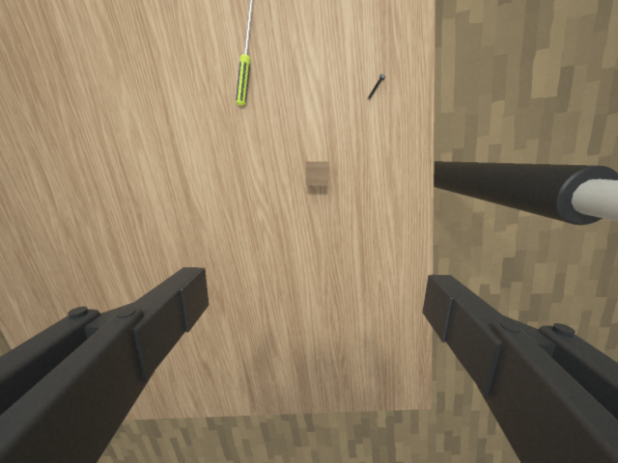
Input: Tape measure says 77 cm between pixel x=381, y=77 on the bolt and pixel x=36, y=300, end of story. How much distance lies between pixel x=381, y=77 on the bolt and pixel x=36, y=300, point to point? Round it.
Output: 77 cm.
